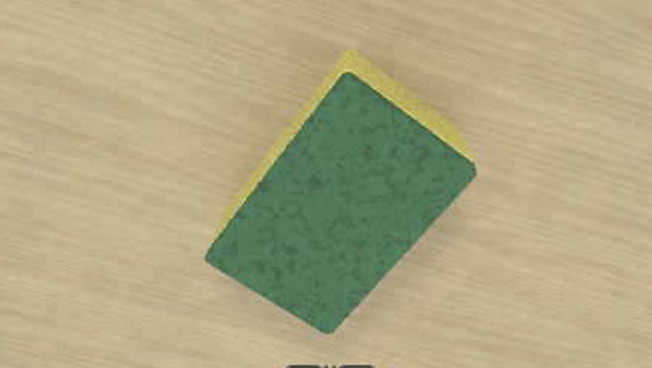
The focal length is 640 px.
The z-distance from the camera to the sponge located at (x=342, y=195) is 0.219 m.
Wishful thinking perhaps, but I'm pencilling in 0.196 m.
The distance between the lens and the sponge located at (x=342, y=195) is 0.219 m.
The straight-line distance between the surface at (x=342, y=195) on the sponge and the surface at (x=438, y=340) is 0.109 m.
